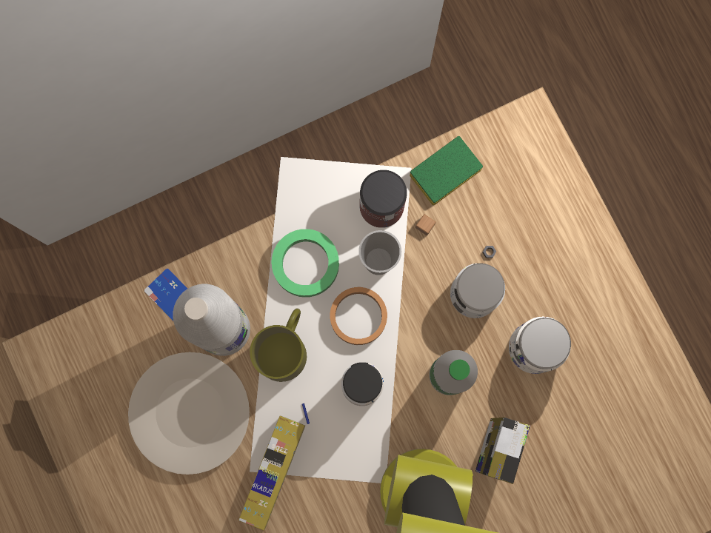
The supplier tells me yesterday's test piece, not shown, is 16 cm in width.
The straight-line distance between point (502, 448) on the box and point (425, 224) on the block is 40 cm.
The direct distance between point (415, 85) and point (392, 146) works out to 16 cm.
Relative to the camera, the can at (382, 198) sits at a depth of 167 cm.
